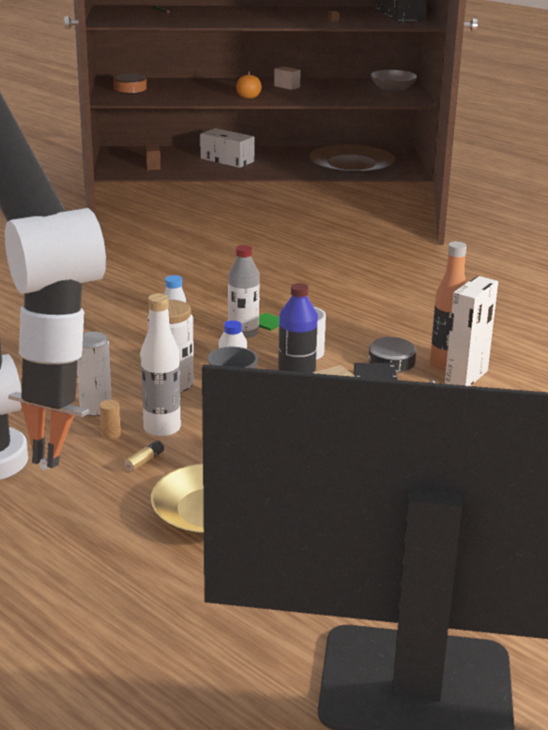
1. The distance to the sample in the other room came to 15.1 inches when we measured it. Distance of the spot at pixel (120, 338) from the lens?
~83.3 inches
